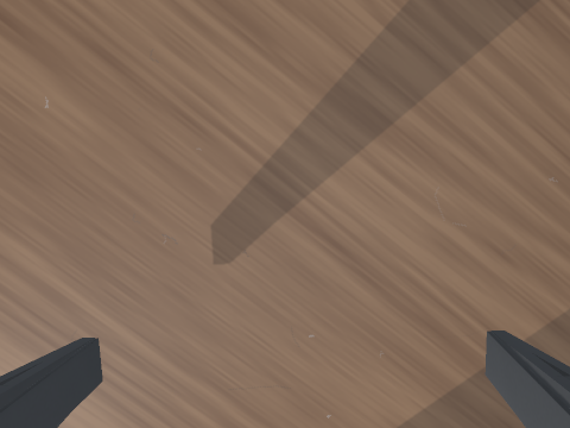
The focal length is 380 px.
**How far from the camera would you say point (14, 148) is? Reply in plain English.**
Around 5.2 inches.

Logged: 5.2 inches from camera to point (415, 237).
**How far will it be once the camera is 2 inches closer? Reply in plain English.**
That would be 3.2 inches.

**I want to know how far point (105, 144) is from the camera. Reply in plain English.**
The depth is 5.3 inches.

